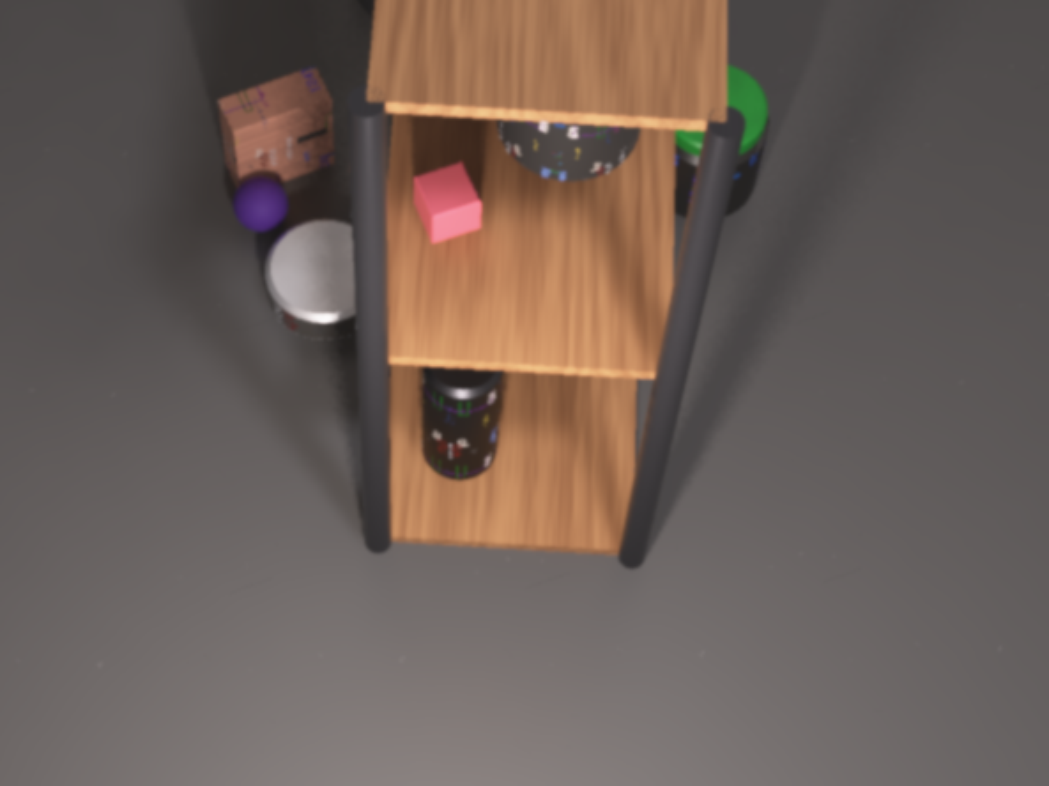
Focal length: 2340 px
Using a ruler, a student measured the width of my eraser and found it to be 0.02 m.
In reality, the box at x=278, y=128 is 0.08 m wide.
